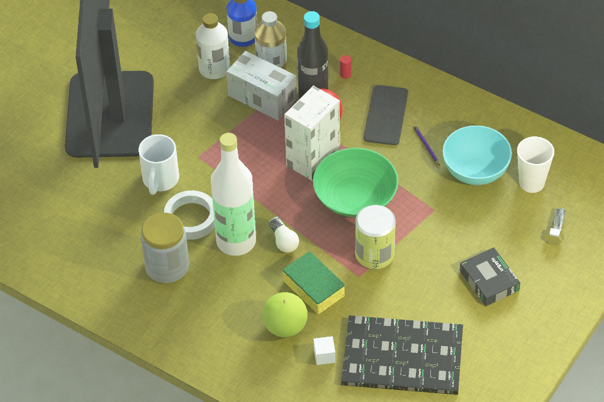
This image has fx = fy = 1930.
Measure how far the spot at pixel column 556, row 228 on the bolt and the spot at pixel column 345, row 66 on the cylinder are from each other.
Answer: 0.56 m.
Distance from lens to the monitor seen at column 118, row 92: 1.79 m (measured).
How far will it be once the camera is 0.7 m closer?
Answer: 1.09 m.
